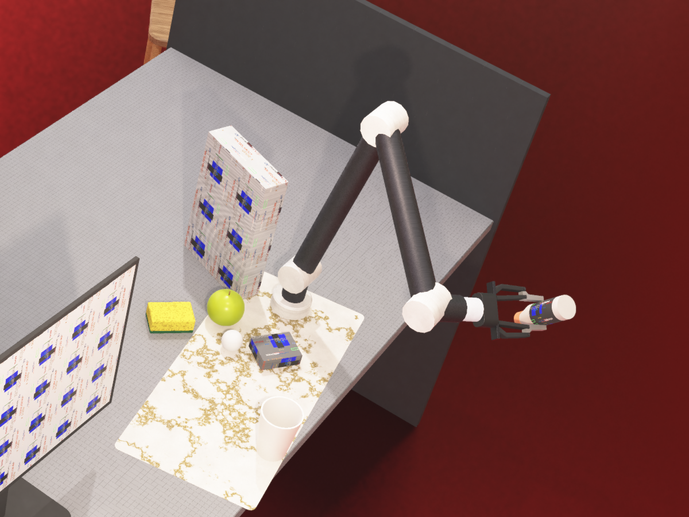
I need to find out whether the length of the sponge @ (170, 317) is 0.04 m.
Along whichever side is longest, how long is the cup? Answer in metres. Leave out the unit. 0.12
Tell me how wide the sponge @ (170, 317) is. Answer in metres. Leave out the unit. 0.06
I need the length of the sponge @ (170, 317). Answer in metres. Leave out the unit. 0.1
